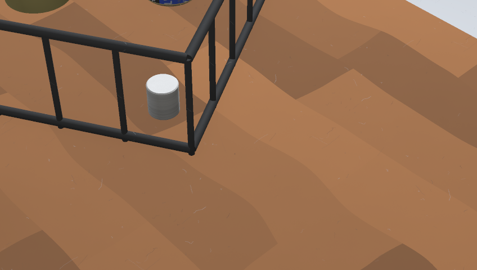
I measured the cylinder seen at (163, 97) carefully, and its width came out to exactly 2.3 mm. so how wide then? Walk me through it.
2.3 mm can't be right, so I'll go by the picture.
Depth ≈ 63.4 cm
Edges: (146, 97), (178, 96)
Apparent span = sqrt((178 - 146)^2 + (97 - 96)^2) = 32 px
Focal length ≈ 880 px
Actual span = depth * apparent span / focal length = 63.4 * 32 / 880 = 2.3 cm
